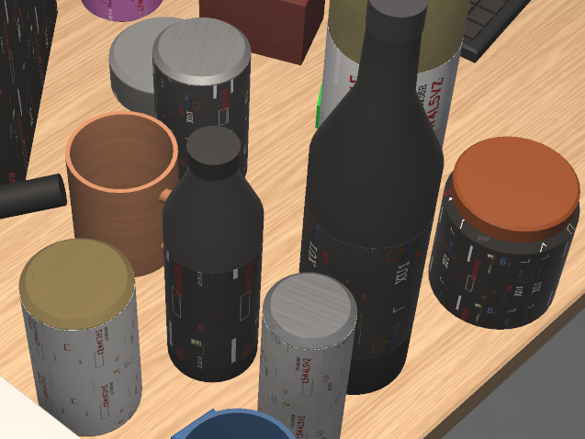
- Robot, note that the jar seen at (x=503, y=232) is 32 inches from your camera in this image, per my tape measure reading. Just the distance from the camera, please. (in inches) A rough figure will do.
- That's 32 inches.
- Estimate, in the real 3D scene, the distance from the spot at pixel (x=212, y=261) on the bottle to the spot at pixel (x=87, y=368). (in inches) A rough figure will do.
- 4 inches
